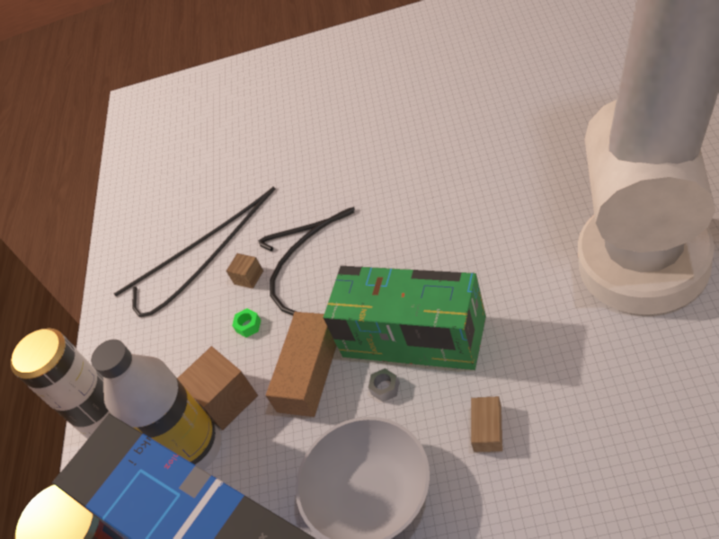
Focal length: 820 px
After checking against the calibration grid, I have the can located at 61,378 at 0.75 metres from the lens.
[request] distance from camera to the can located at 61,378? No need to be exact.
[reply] 0.75 metres
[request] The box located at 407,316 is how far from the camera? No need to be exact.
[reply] 0.75 metres
